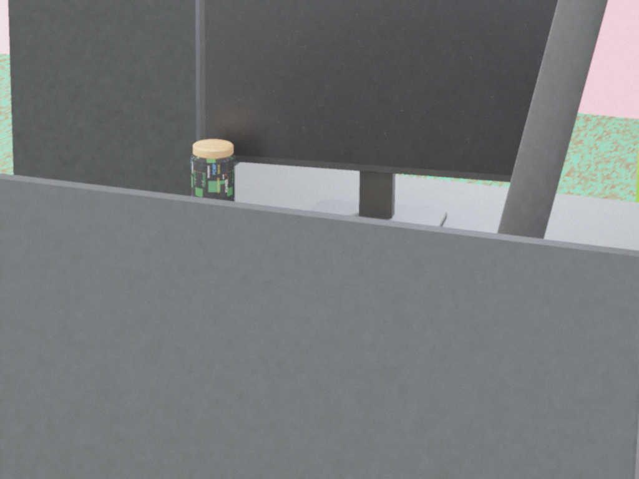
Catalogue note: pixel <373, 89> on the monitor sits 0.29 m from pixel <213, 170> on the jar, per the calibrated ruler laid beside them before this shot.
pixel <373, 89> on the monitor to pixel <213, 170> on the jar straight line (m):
0.29
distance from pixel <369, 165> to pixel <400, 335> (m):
1.09
